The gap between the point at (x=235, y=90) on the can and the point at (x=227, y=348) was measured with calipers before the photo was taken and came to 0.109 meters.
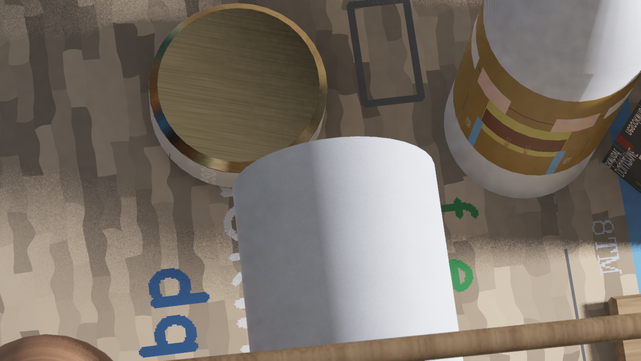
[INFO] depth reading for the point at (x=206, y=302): 0.946 meters
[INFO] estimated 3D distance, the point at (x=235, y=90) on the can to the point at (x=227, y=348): 0.109 meters
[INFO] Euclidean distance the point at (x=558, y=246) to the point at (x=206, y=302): 0.154 meters
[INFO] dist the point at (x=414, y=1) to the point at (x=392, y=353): 0.377 meters
